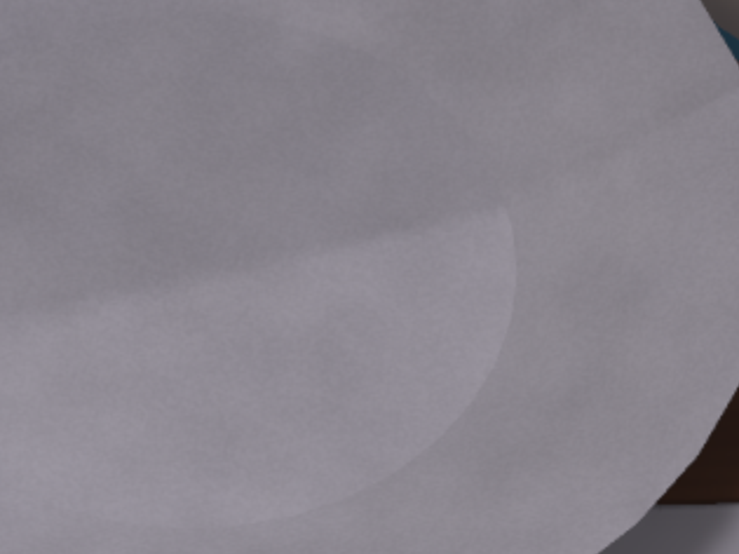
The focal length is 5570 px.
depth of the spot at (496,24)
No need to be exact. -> It's 0.87 m away.
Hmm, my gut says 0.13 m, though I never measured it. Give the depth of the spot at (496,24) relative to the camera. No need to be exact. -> Roughly 0.87 m.
